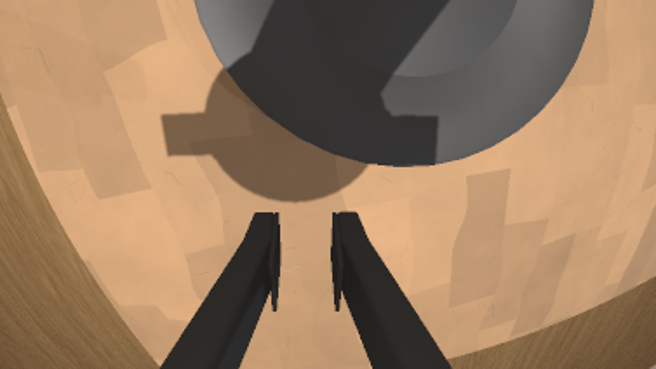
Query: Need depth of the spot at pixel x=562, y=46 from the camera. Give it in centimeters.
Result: 18.3
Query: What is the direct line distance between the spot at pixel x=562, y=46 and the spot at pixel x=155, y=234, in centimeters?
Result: 30.5
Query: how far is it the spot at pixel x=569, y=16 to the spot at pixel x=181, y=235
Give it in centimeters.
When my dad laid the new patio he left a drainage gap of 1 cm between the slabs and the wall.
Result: 30
